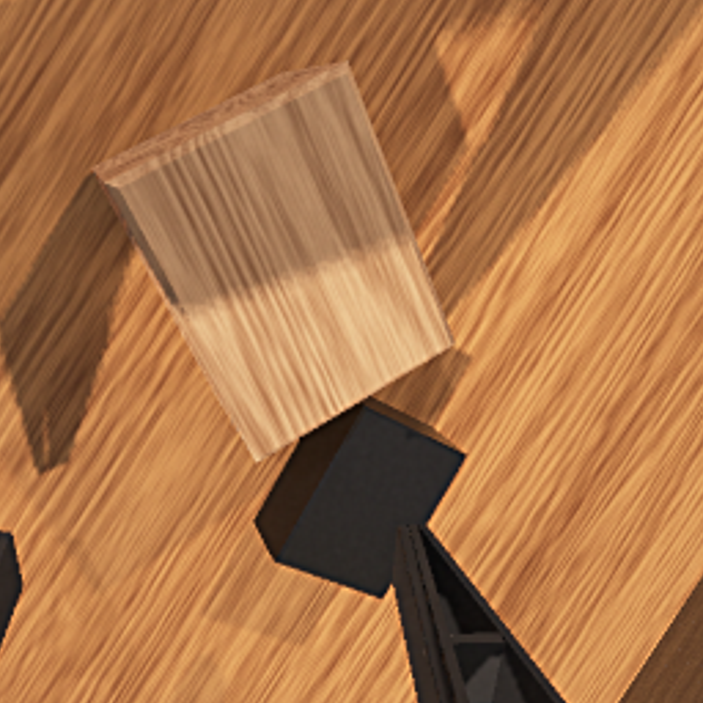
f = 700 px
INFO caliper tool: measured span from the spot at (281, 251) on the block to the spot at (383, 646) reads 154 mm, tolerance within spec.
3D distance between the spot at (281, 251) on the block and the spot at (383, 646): 154 mm.
